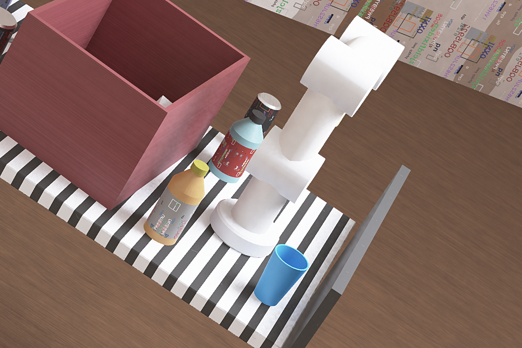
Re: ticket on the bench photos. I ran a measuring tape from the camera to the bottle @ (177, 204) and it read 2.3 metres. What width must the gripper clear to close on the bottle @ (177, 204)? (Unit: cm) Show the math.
Depth ≈ 230.0 cm, as given
Endpoints: (163, 191), (195, 211)
Span in the image = √((195 − 163)² + (211 − 191)²) = 38 px
Focal length ≈ 1680 px
Real span = depth × span in the image ÷ focal length = 230.0 × 38 ÷ 1680 = 5.2 cm
